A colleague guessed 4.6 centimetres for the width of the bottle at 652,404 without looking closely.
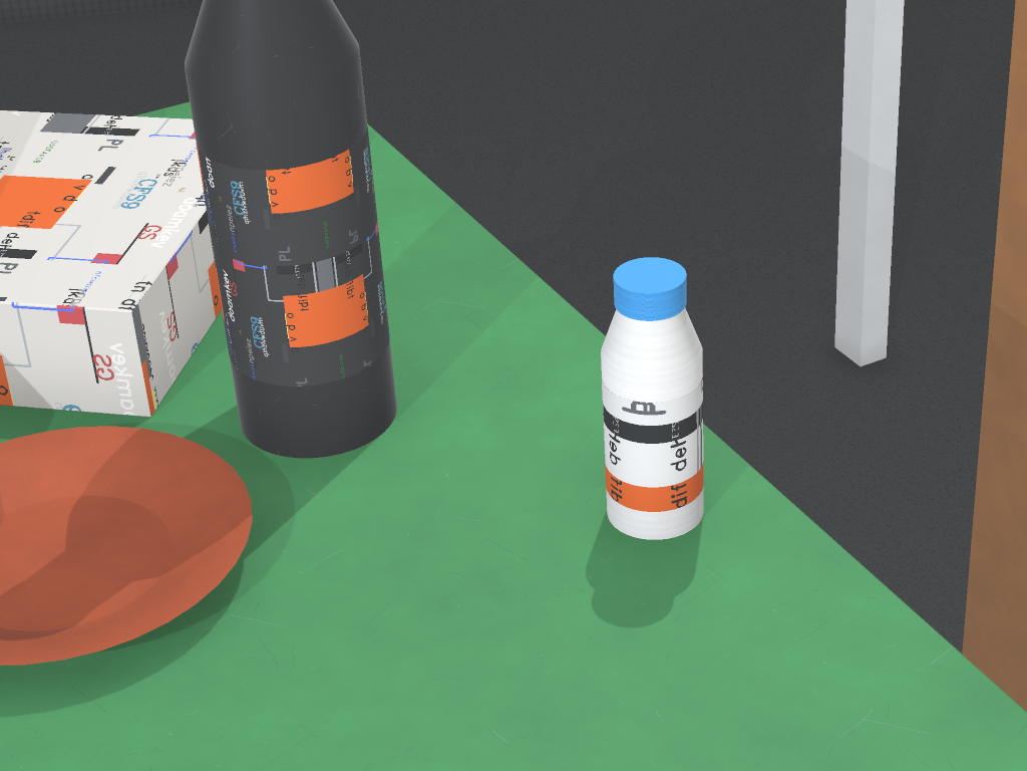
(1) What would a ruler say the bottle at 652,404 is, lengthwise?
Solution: 12.5 centimetres
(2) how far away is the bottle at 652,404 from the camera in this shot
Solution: 84.2 centimetres
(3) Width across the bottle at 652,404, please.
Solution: 4.2 centimetres
